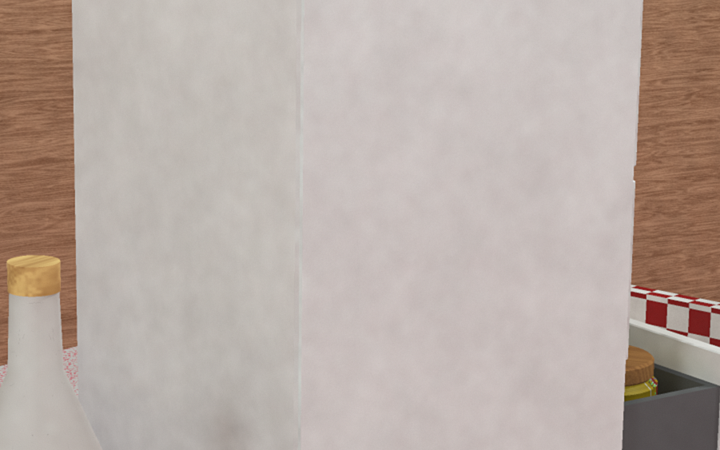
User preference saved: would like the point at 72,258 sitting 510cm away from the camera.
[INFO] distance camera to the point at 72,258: 441cm.
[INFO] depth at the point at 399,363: 151cm.
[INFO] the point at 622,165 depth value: 159cm.
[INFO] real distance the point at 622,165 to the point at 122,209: 36cm.
